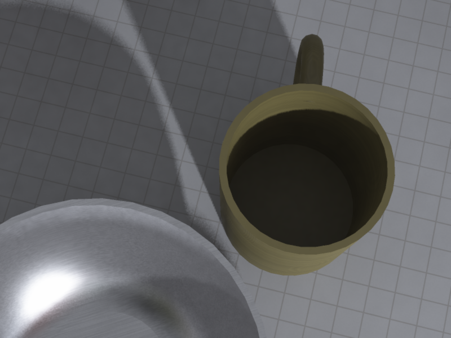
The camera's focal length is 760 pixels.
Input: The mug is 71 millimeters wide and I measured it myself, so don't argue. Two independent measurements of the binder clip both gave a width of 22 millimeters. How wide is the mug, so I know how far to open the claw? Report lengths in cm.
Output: 7.1cm
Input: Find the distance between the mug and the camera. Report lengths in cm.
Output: 39.7cm
